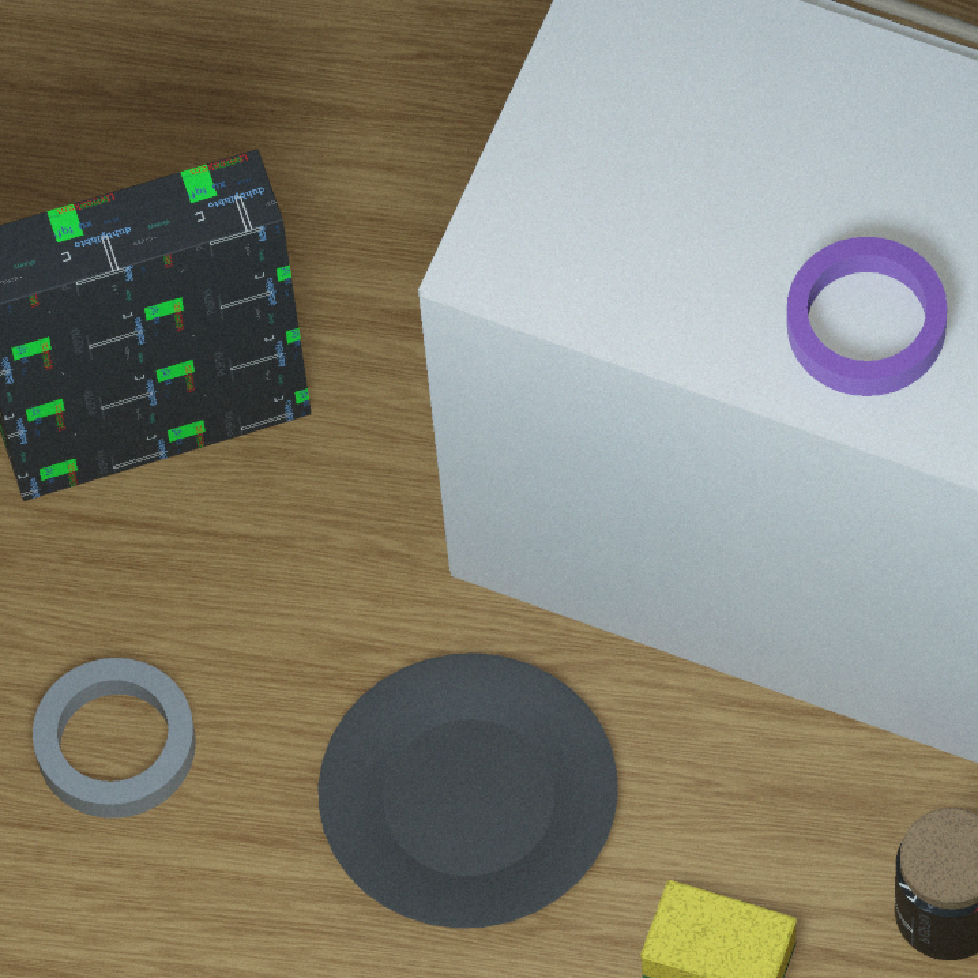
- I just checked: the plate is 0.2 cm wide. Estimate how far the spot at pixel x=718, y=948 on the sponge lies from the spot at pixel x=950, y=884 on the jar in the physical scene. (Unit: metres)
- around 0.17 m
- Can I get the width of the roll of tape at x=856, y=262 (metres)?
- around 0.1 m
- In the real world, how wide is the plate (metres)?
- Roughly 0.2 m. The 0.2 cm figure must have the wrong number or unit.
